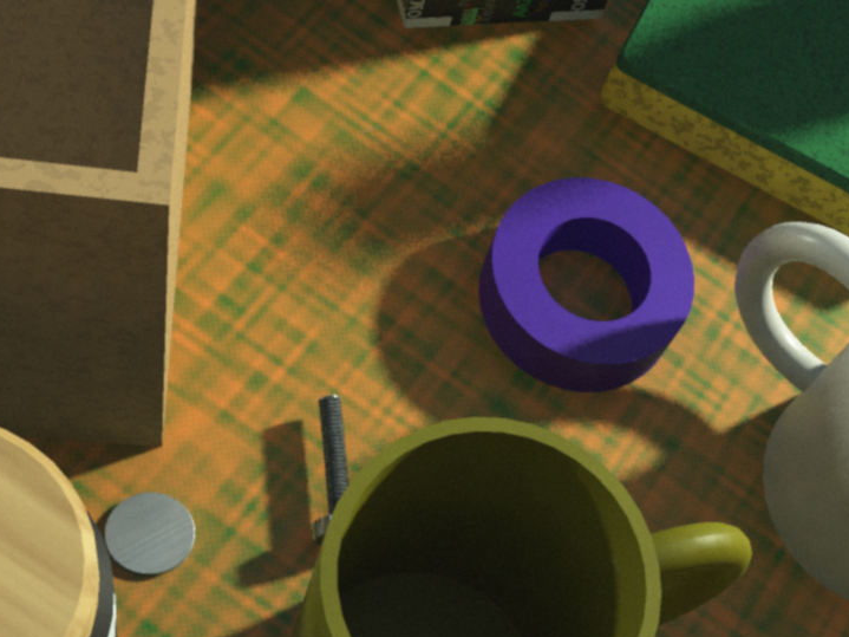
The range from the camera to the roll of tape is 43.1 cm.
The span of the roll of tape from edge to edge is 5.5 cm.
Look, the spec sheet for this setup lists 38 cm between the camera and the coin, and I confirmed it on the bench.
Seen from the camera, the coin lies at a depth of 38 cm.
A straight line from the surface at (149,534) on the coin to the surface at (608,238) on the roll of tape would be 15.1 cm long.
